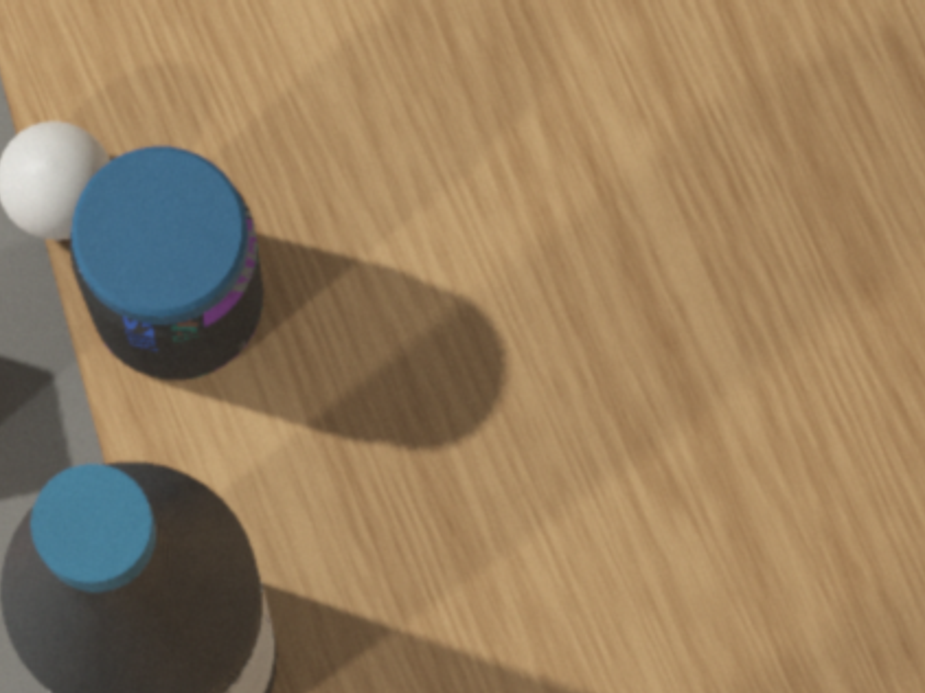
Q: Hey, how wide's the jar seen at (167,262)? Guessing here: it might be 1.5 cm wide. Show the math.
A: Depth: about 88.6 cm
Edge pixels: (82, 291), (255, 234)
Apparent size = sqrt((255 - 82)^2 + (291 - 234)^2) = 182 px
Focal length: about 2620 px
Physical size = depth * apparent size / focal length = 88.6 * 182 / 2620 = 6.2 cm
